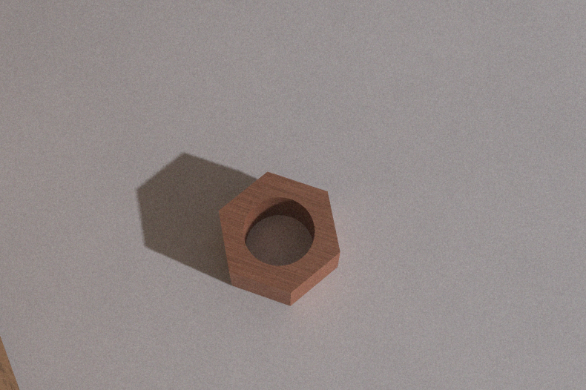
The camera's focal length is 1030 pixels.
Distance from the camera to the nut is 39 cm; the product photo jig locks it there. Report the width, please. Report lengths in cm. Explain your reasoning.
Distance ≈ 39.0 cm (your figure)
Edges: (225, 249), (334, 227)
Apparent size = √((334 − 225)² + (249 − 227)²) = 111 px
True size = distance × apparent size ÷ focal length = 39.0 × 111 ÷ 1030 = 4.2 cm
